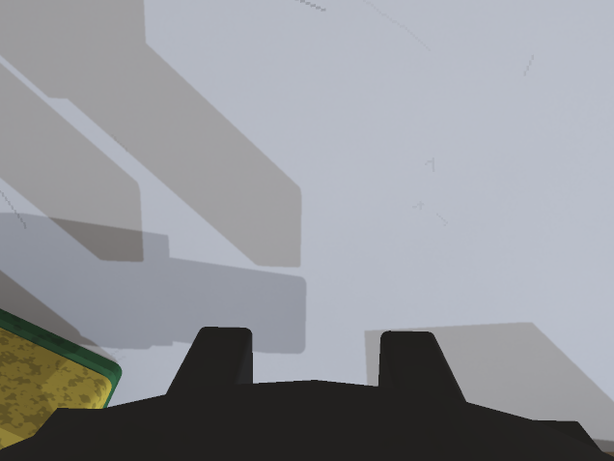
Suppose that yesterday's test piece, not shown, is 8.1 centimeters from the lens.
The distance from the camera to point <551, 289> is 13 centimeters.
